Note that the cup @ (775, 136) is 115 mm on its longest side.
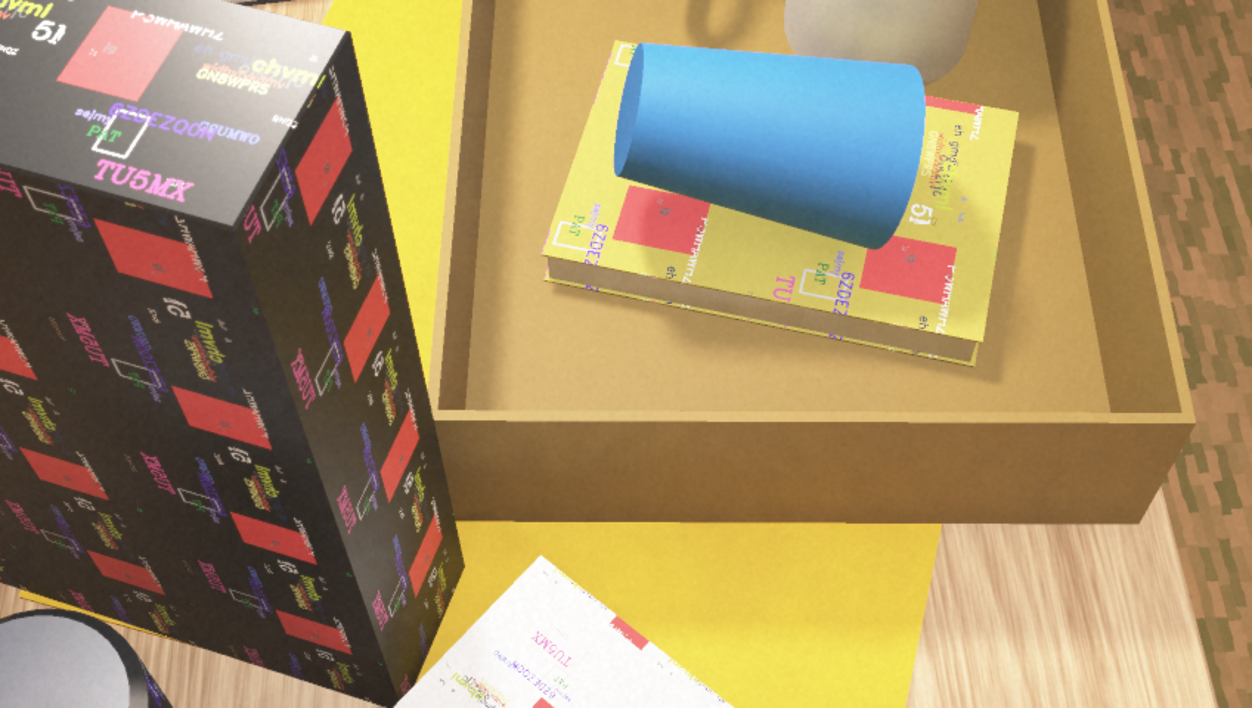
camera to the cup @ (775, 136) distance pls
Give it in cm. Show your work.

Real span ≈ 11.5 cm (given)
Edges: (618, 112), (919, 161)
Span in the image = √((919 − 618)² + (161 − 112)²) = 305 px
Focal length ≈ 1620 px
Depth = focal length × real span / span in the image = 1620 × 11.5 / 305 = 61.1 cm
